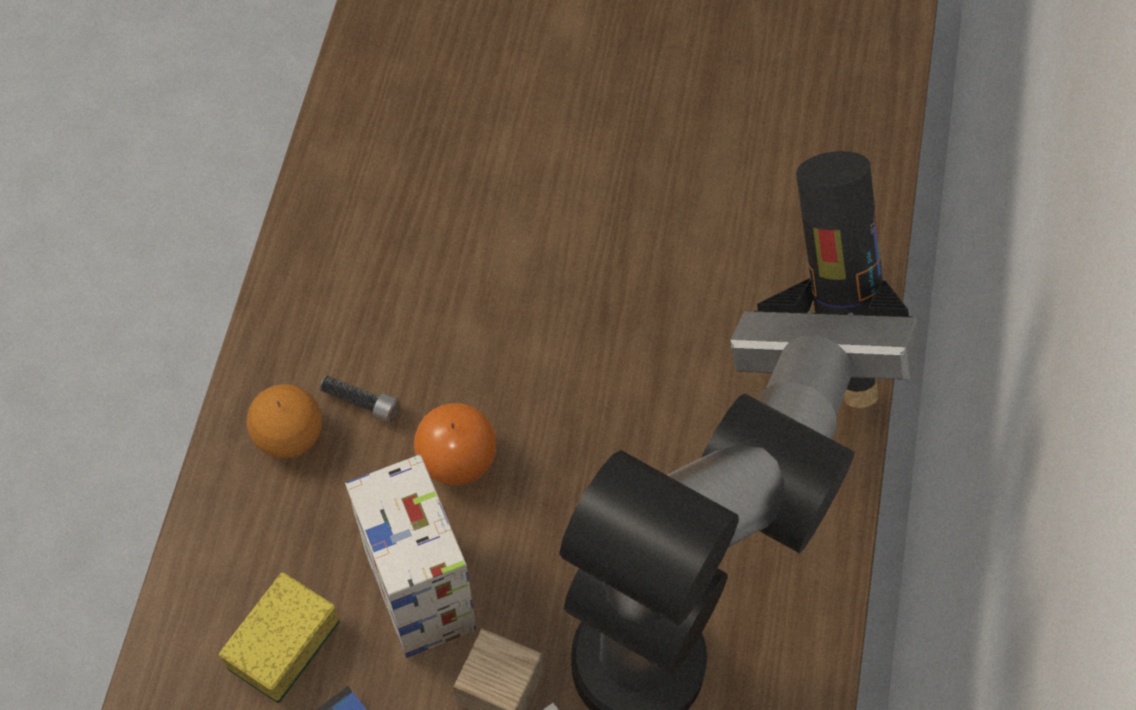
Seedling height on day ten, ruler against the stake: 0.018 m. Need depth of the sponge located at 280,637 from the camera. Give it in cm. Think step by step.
Real size ≈ 6.3 cm
Edges: (249, 613), (311, 660)
Apparent size = sqrt((311 - 249)^2 + (660 - 613)^2) = 78 px
Focal length ≈ 1680 px
Distance = focal length * real size / apparent size = 1680 * 6.3 / 78 = 135.7 cm
